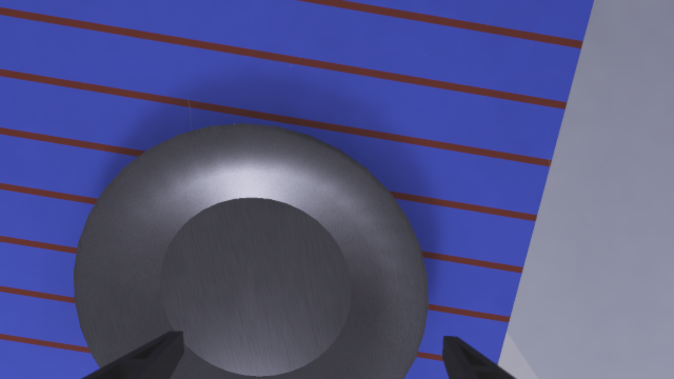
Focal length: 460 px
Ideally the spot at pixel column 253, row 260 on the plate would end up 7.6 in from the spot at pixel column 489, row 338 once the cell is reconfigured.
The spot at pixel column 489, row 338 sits 11.8 in from the camera.
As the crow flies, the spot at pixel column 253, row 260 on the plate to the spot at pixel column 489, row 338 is 6.3 in.
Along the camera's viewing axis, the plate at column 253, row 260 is 11.3 in out.
